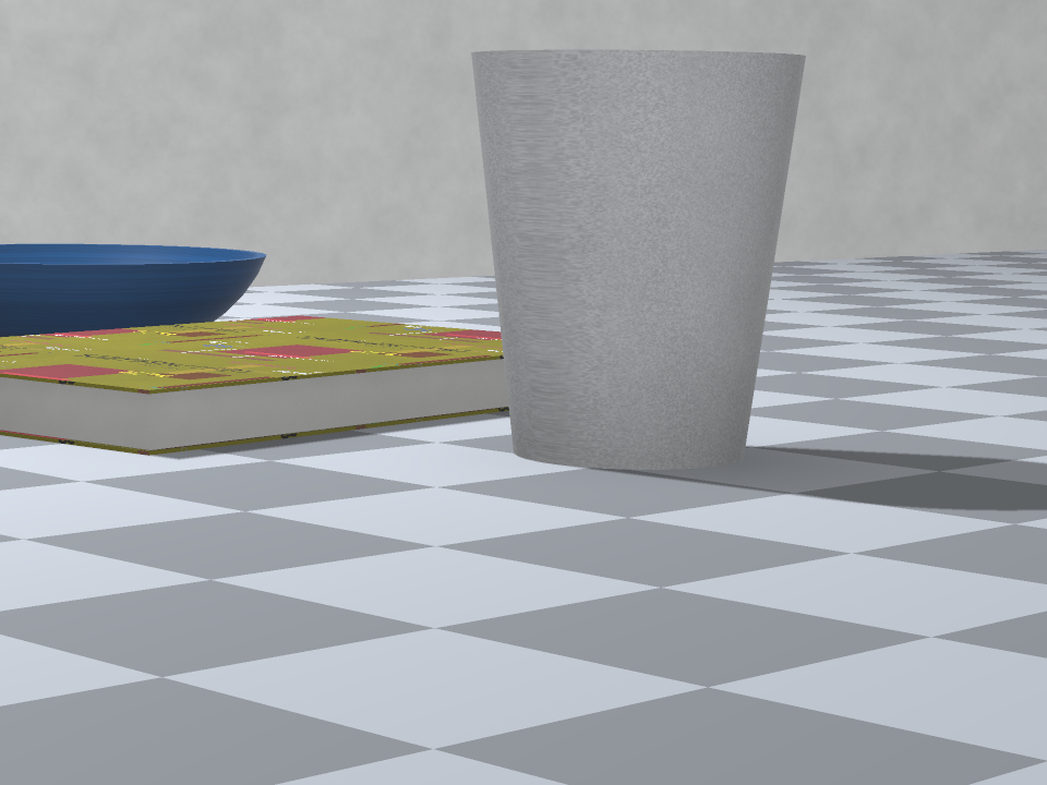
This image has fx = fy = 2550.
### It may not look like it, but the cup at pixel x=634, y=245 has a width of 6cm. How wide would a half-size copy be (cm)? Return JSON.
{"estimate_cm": 3}

